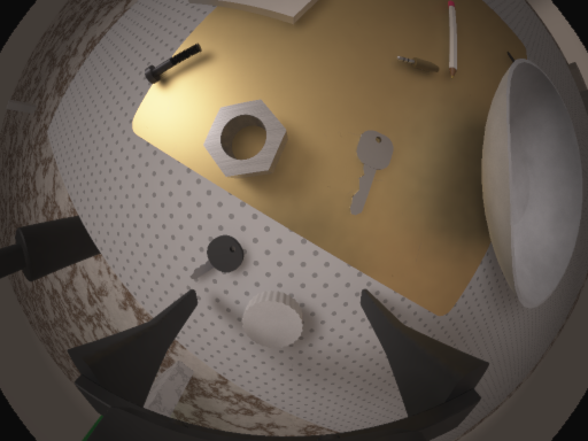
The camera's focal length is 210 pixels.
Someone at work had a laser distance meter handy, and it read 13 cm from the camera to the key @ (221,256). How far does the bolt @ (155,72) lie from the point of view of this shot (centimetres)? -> 10.5
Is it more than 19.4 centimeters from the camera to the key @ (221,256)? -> No
